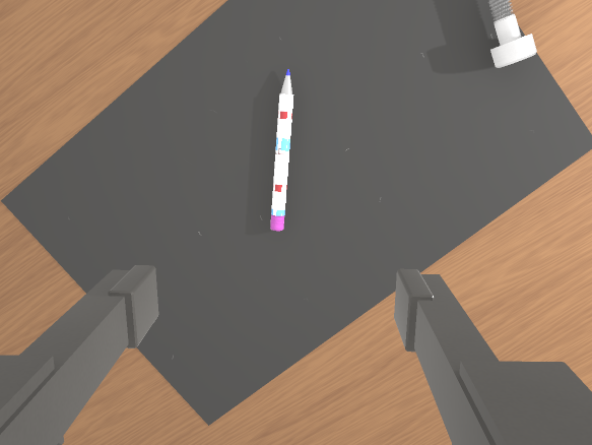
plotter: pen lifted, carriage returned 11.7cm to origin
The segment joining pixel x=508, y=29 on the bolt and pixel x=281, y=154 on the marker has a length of 19.4cm.
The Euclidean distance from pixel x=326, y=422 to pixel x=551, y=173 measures 29.8cm.
